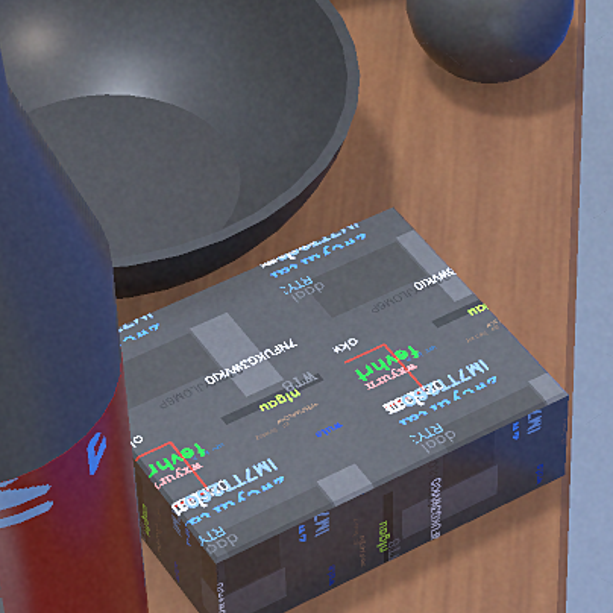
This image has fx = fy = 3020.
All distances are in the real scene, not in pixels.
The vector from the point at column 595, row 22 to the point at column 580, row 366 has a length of 359 millimeters.
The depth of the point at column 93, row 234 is 526 millimeters.
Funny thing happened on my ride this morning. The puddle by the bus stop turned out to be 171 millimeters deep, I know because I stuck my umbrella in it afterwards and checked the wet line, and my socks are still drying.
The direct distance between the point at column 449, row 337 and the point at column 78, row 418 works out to 159 millimeters.
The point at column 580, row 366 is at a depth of 2004 millimeters.
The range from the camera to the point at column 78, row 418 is 530 millimeters.
